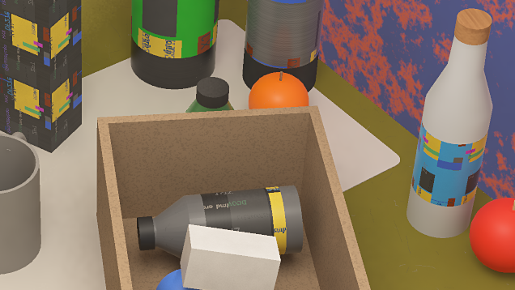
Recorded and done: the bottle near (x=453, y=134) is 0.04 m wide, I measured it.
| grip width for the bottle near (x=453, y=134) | 0.04 m. |
